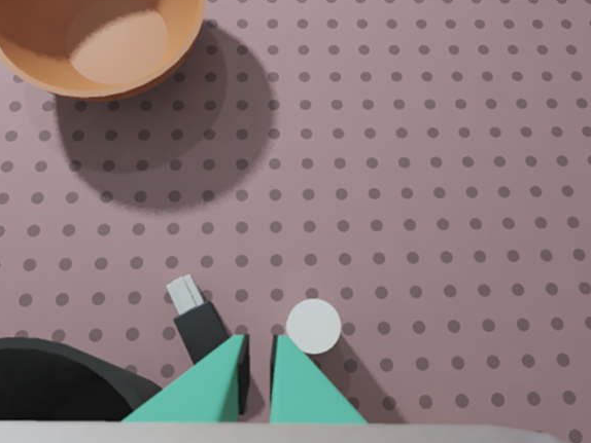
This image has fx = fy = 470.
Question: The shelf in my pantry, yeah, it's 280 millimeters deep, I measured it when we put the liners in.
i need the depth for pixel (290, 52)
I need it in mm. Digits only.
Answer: 256

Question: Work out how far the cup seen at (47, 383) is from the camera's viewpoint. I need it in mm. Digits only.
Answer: 175

